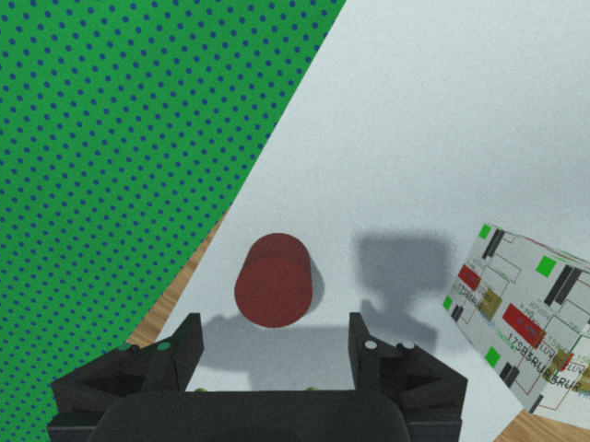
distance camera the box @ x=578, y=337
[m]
0.131 metres
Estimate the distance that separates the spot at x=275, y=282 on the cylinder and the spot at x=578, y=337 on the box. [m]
0.142 metres
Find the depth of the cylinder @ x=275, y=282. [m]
0.183 metres
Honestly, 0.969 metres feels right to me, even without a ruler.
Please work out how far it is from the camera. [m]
0.183 metres
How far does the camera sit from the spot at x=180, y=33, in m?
0.977 metres
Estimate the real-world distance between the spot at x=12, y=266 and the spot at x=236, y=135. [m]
0.893 metres
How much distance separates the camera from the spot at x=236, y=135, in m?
1.052 metres
